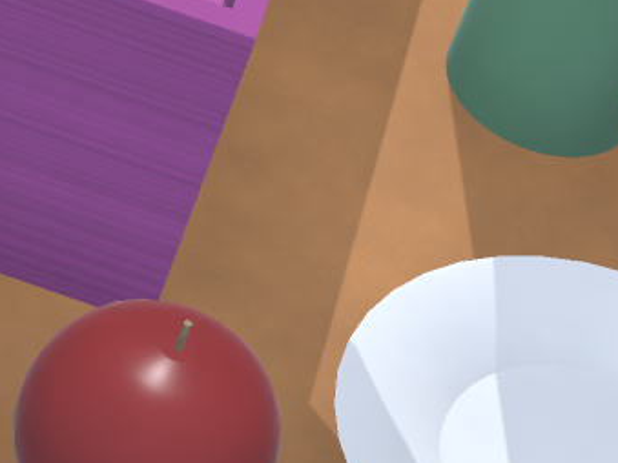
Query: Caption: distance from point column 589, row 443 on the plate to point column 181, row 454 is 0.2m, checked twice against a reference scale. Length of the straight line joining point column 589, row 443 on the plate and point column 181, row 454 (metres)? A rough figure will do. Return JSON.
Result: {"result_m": 0.2}
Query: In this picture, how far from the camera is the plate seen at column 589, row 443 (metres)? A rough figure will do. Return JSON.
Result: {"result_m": 1.8}
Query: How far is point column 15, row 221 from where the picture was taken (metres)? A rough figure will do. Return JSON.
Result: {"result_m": 1.8}
